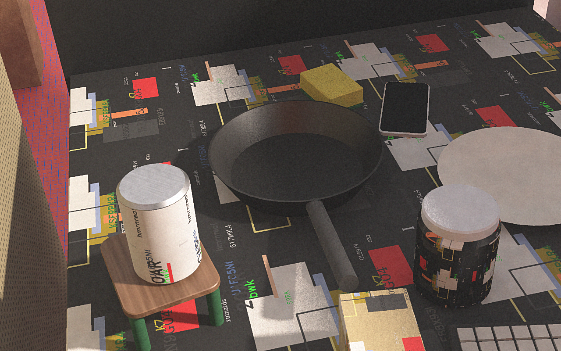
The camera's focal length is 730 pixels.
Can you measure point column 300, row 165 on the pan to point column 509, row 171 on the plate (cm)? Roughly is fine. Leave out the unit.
29
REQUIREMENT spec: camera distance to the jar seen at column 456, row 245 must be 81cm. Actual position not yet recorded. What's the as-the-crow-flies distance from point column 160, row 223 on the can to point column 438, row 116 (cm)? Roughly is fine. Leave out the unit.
56
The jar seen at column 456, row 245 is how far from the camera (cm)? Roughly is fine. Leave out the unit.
75
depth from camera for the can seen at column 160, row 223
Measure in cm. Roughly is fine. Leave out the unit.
72
